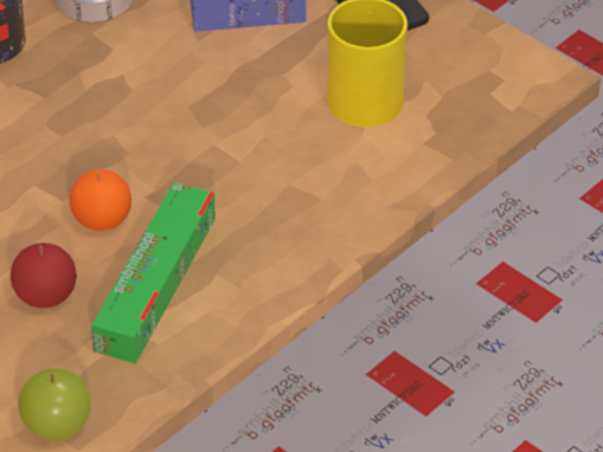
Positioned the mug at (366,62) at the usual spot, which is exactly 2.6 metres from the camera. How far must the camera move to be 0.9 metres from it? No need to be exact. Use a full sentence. Going by the figure you gave, it's 1.7 metres.
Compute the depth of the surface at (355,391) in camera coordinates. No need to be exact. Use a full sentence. The depth of the surface at (355,391) is 3.5 metres.
